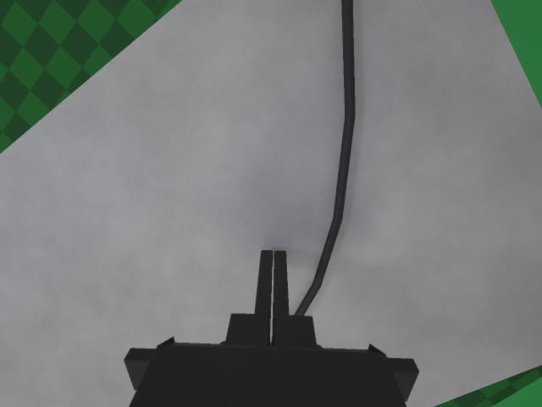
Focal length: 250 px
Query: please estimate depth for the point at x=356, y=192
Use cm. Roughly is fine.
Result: 17 cm
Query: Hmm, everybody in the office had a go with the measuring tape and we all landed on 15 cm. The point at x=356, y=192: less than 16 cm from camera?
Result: Yes
